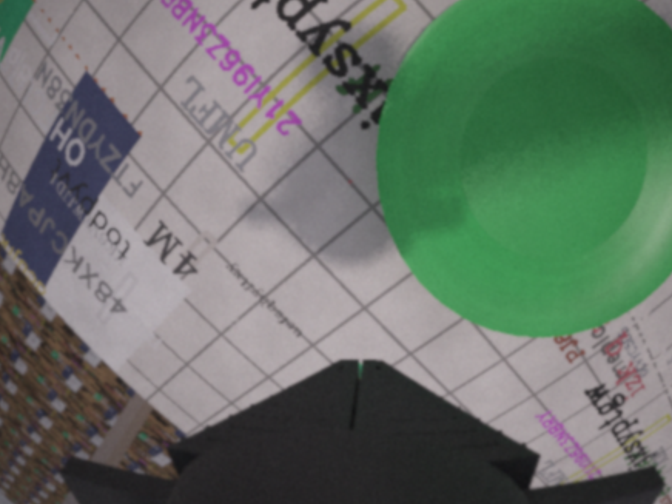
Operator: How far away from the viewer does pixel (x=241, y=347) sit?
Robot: ~27.3 cm
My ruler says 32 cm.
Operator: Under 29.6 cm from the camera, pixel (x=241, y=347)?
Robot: no
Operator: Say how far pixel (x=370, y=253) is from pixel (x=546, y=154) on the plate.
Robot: ~13.1 cm
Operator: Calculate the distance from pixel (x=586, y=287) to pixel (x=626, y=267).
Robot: ~3.4 cm
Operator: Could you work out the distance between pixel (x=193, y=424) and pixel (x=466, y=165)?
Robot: ~33.2 cm
